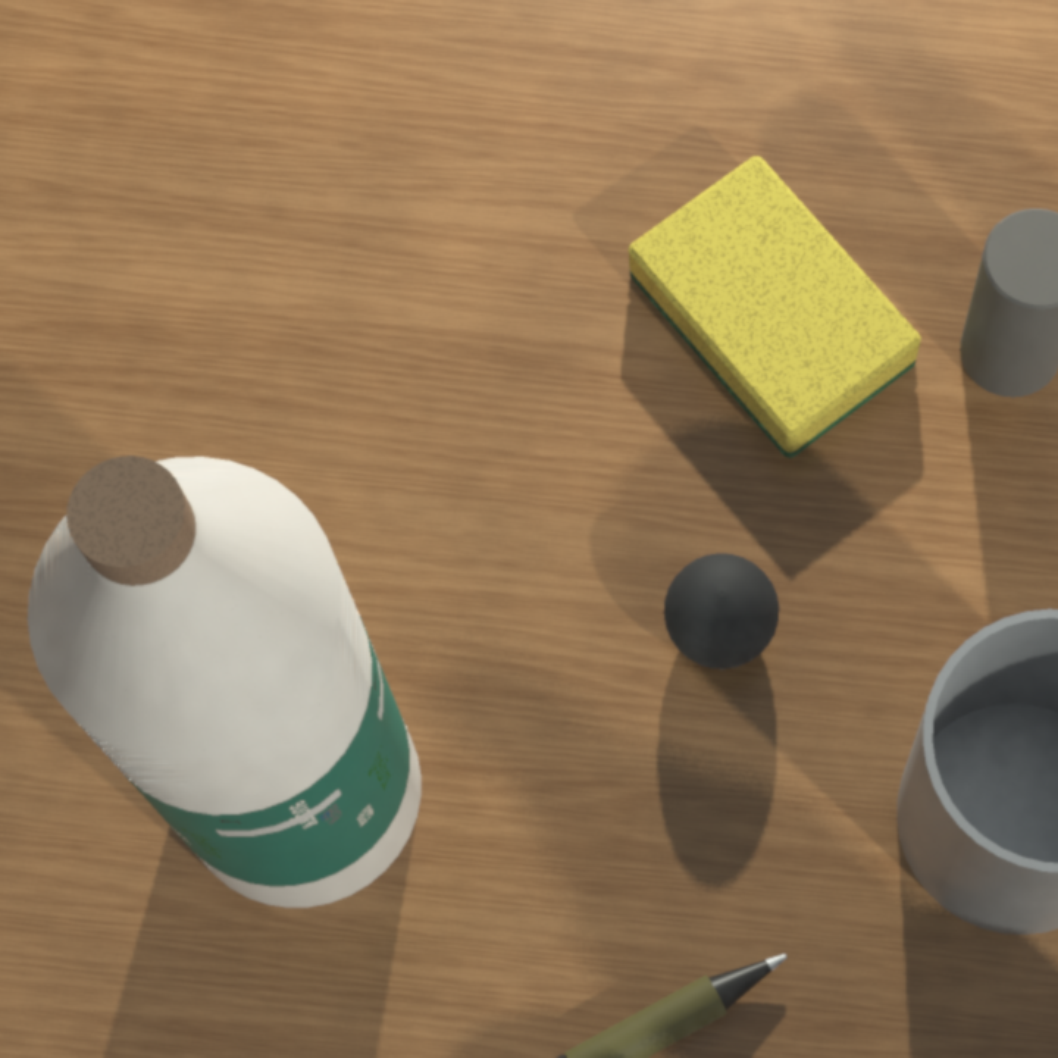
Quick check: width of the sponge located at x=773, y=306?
~70 mm
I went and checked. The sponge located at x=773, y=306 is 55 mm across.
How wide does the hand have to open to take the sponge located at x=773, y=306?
55 mm
